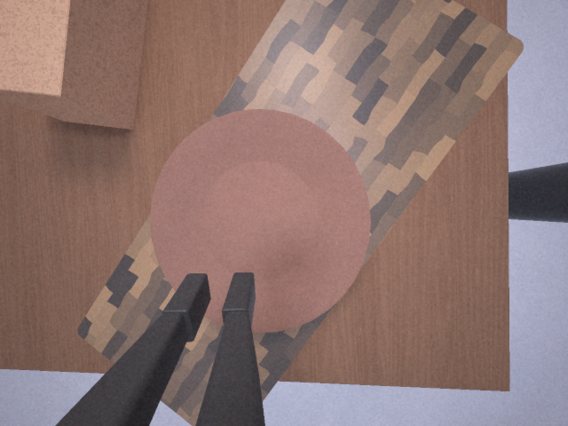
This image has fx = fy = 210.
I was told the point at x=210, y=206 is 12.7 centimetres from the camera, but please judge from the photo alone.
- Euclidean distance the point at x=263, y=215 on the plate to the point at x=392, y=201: 14.3 centimetres
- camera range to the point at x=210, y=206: 24.3 centimetres
